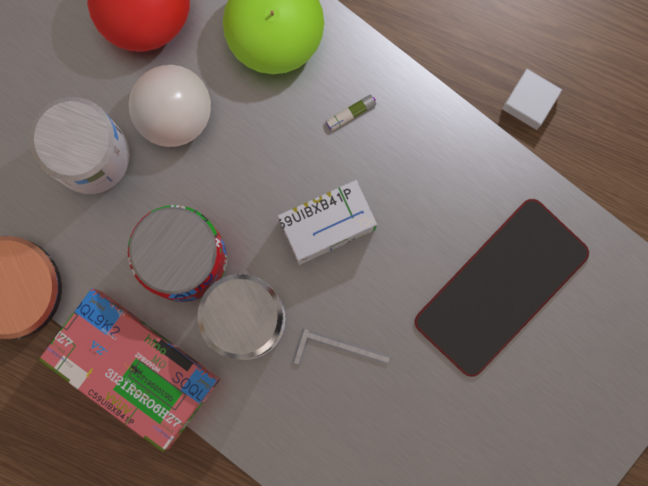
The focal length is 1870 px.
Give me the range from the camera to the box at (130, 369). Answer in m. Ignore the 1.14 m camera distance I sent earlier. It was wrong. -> 1.49
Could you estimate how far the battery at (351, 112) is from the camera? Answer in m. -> 1.57
